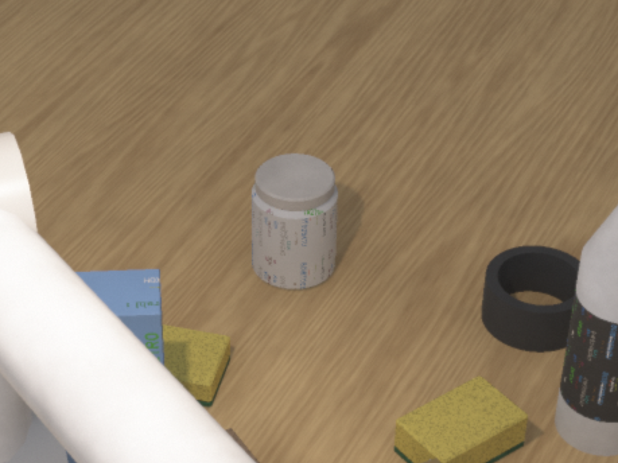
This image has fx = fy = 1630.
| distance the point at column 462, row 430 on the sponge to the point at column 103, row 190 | 515 millimetres |
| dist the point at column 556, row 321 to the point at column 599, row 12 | 623 millimetres |
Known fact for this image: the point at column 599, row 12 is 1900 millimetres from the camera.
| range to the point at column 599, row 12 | 1900 millimetres |
